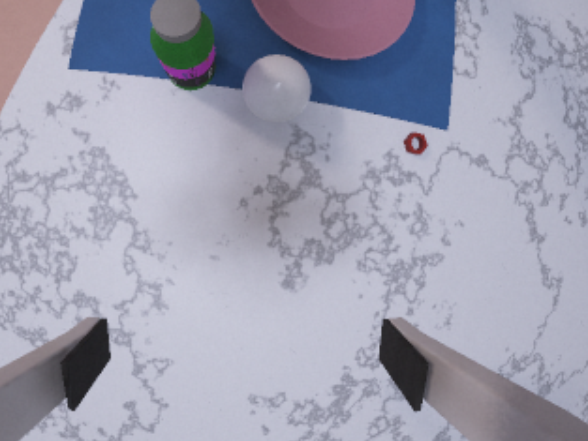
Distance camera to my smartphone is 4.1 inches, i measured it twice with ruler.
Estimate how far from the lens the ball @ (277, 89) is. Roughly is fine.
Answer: around 12 inches
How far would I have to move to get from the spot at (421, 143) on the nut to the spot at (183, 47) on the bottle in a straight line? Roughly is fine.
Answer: around 10 inches
